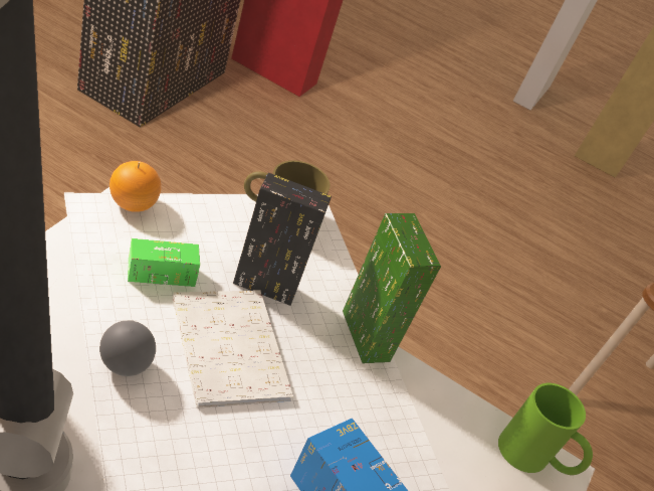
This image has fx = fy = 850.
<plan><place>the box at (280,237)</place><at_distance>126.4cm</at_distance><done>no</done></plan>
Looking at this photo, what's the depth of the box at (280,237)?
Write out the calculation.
Physical size ≈ 8.4 cm
Edge pixels: (249, 228), (310, 250)
Size in the image = √((310 − 249)² + (250 − 228)²) = 65 px
Distance from the camera = focal length × physical size / size in the image = 850 × 8.4 / 65 = 109.8 cm
